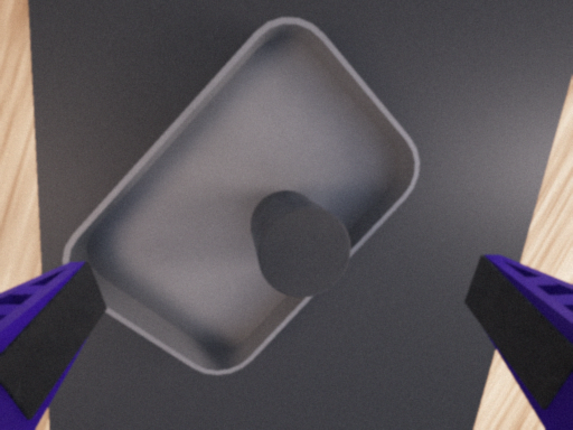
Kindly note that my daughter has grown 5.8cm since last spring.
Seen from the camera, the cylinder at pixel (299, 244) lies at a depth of 10.6cm.
